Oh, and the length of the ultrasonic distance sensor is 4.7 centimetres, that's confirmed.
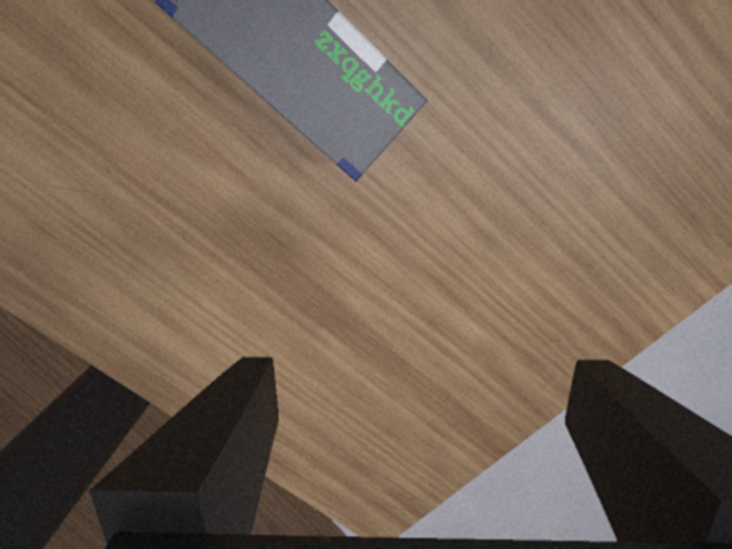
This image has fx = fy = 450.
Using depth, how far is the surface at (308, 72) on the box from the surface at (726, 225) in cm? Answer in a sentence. Measured in 3D, the distance from the surface at (308, 72) on the box to the surface at (726, 225) is 21.7 centimetres.
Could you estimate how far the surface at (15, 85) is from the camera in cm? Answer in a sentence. Along the camera's viewing axis, the surface at (15, 85) is 21 centimetres out.
